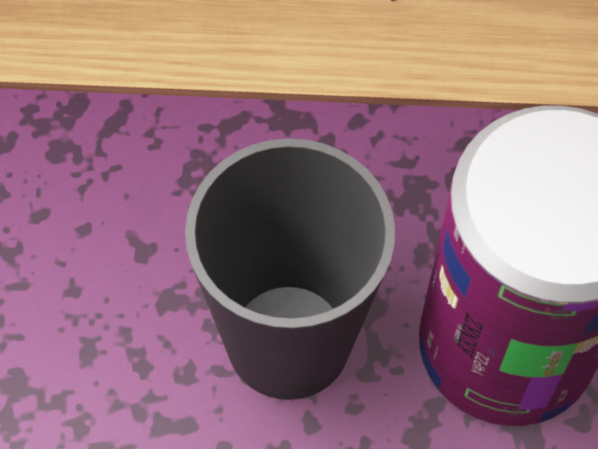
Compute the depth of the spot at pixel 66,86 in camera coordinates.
Approximately 58 cm.
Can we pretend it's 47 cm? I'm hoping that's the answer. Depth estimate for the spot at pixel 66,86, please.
Approximately 58 cm.
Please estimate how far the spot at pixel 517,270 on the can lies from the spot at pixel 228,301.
Approximately 9 cm.
